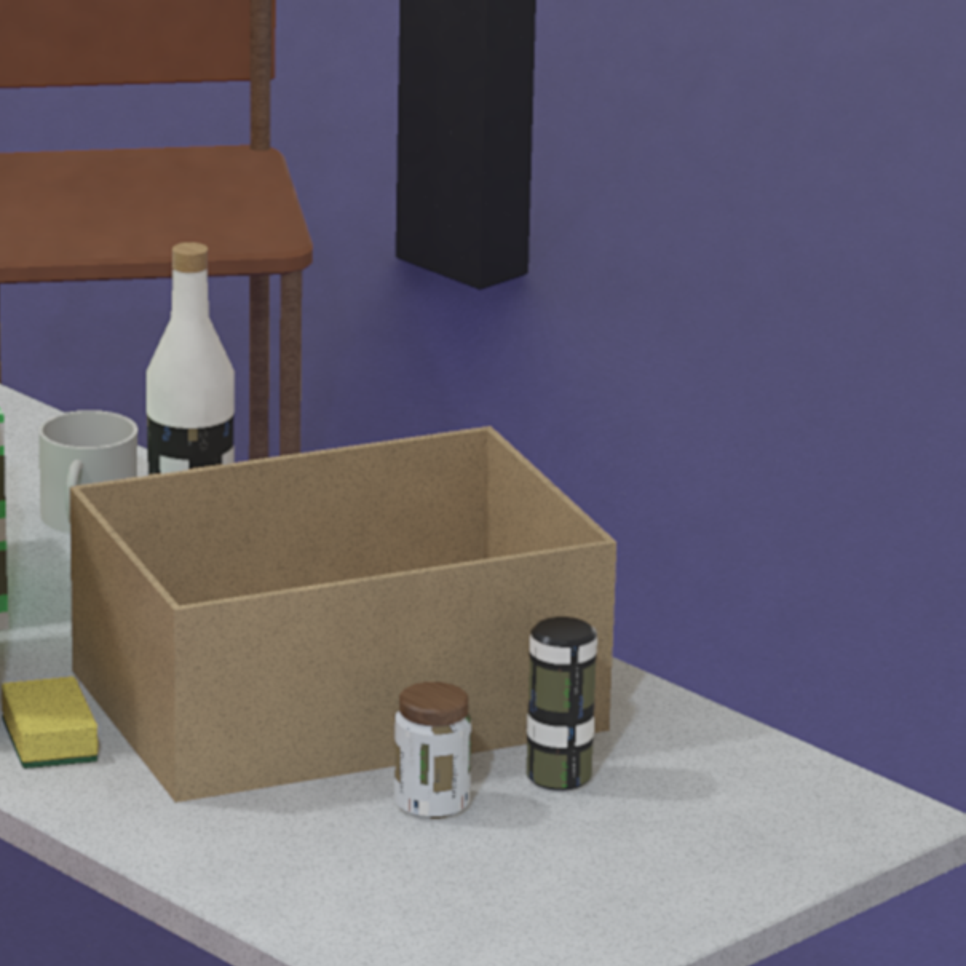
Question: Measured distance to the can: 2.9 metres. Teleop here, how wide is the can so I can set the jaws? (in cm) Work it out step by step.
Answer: Distance = 290.0 cm (from the question)
Endpoints: (529, 702), (593, 705)
Span in pixels = sqrt((593 - 529)**2 + (705 - 702)**2) = 64 px
Focal length ~ 4770 px
Actual span = distance * span in pixels / focal length = 290.0 * 64 / 4770 = 3.9 cm
